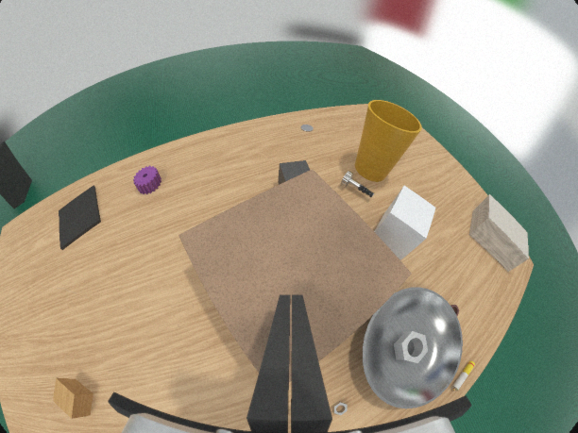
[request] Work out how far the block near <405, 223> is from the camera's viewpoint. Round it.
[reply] 8 inches
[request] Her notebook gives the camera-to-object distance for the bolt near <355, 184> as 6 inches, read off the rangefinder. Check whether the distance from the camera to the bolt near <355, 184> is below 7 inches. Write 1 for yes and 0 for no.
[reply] 1
